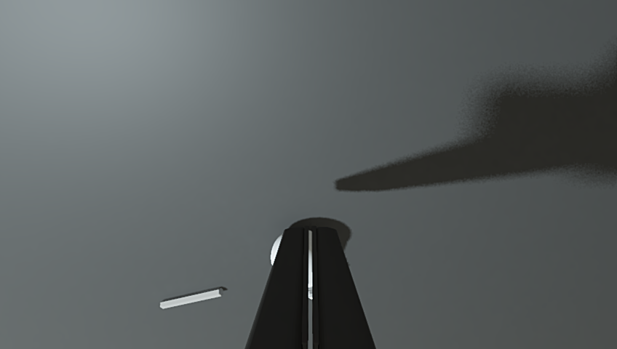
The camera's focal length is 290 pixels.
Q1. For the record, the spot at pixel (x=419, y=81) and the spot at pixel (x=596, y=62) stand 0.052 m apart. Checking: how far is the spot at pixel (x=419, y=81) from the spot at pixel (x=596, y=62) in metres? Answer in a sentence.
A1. In the real scene, the spot at pixel (x=419, y=81) and the spot at pixel (x=596, y=62) are separated by 0.052 m, point to point.

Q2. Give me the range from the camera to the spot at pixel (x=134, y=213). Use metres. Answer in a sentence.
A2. In camera coordinates, the spot at pixel (x=134, y=213) has a depth of 0.135 m.

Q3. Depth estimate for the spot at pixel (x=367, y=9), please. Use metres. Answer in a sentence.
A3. The camera sees the spot at pixel (x=367, y=9) at a depth of 0.078 m.

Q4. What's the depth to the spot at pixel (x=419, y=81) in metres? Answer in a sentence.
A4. The distance from the camera to the spot at pixel (x=419, y=81) is 0.091 m.

